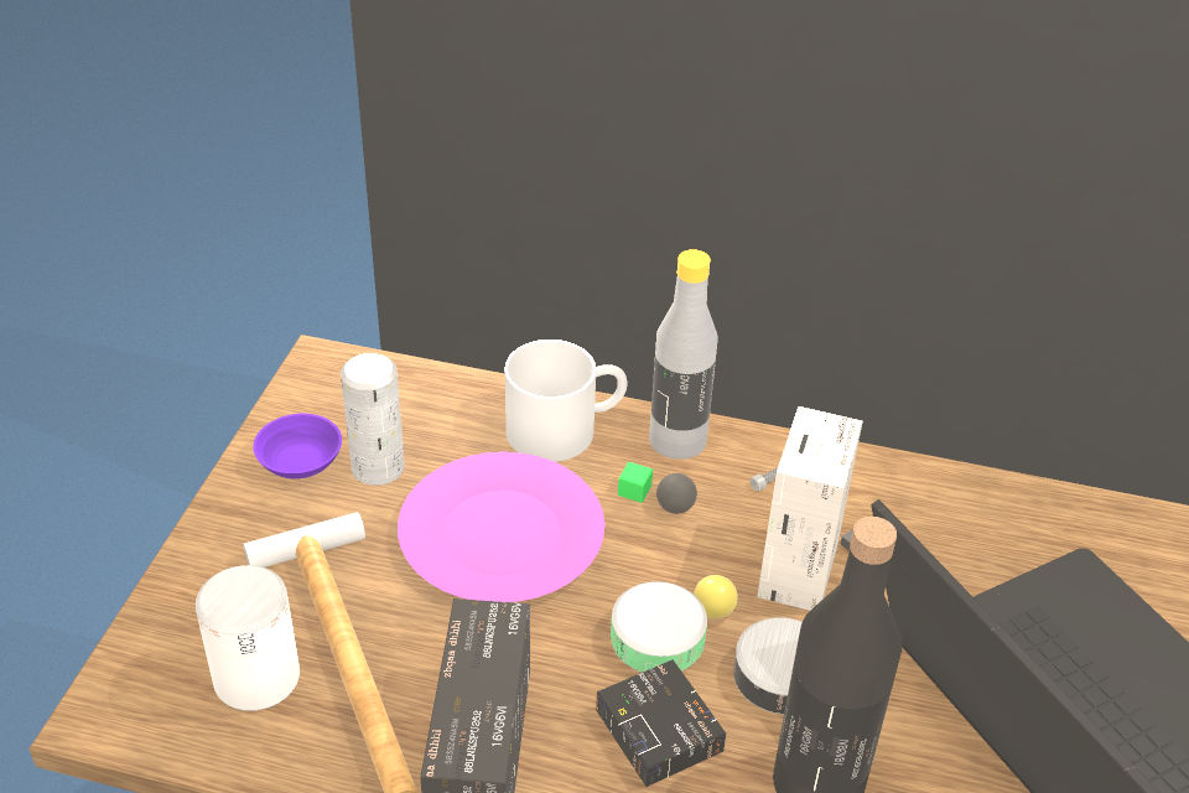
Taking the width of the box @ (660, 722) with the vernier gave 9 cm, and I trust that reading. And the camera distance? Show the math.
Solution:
Actual span ≈ 9.0 cm (given)
Edges: (621, 747), (699, 696)
Span in the image = √((699 − 621)² + (747 − 696)²) = 93 px
Focal length ≈ 1460 px
Distance = focal length × actual span ÷ span in the image = 1460 × 9.0 ÷ 93 = 141.3 cm
